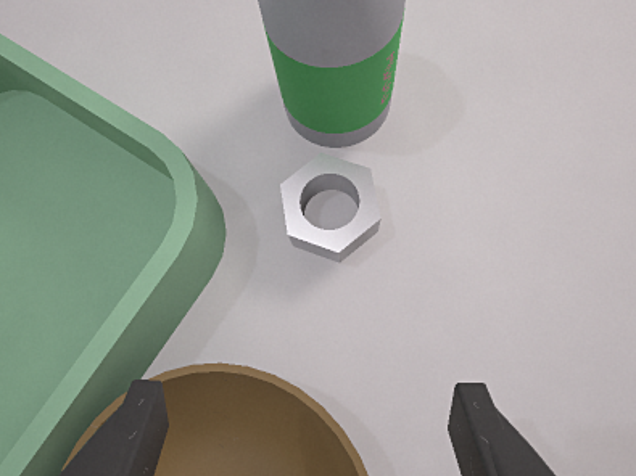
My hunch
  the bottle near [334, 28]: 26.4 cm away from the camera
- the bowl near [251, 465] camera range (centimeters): 20.7
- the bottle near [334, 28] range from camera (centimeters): 16.4
